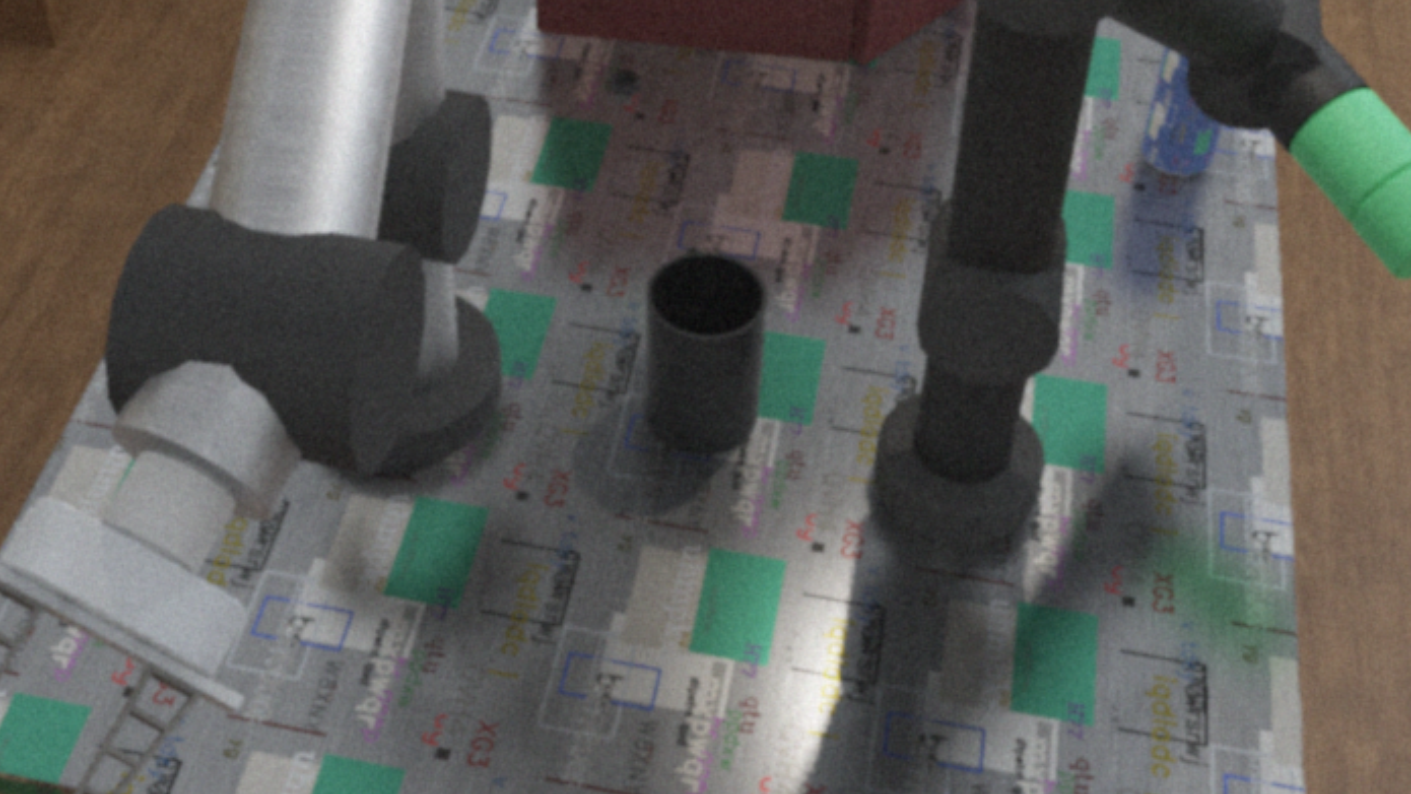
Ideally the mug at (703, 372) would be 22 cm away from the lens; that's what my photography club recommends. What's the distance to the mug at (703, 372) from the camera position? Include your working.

Physical size ≈ 7.1 cm
Opposite edges: (646, 348), (762, 352)
Size in the image = sqrt((762 - 646)^2 + (352 - 348)^2) = 116 px
Focal length ≈ 1990 px
Depth = focal length * physical size / size in the image = 1990 * 7.1 / 116 = 121.8 cm
